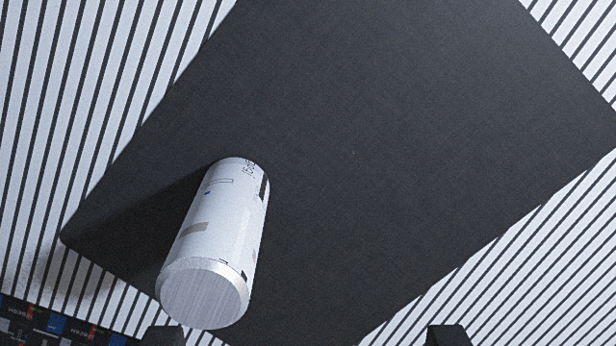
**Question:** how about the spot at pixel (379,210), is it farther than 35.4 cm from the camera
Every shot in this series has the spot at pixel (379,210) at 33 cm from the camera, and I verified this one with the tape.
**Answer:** nope

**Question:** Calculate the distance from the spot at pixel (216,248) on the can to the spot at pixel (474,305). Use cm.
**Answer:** 24.3 cm

